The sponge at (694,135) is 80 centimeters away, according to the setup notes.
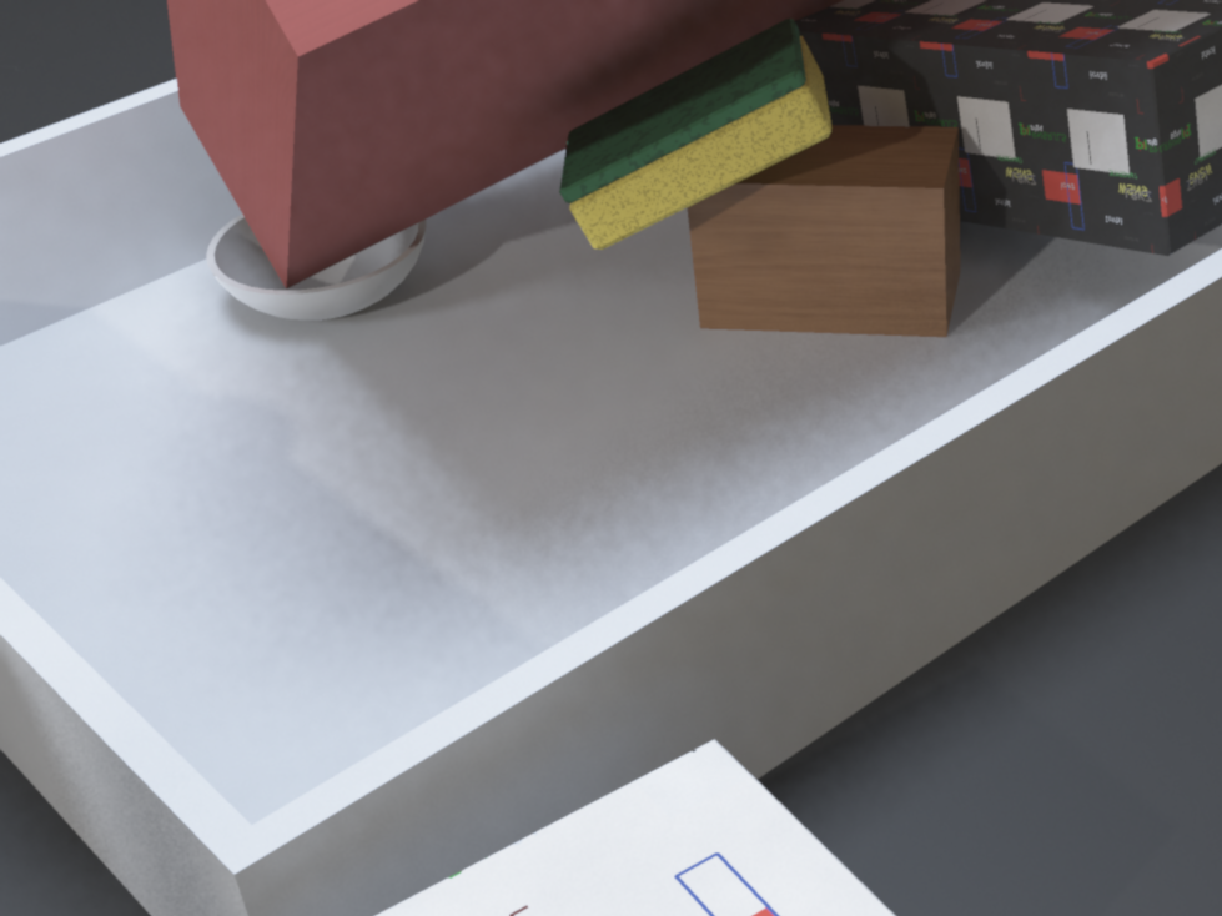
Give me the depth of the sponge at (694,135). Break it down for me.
Distance ~ 80.0 cm (your figure)
No estimate is needed, so the answer is 80.0 cm.
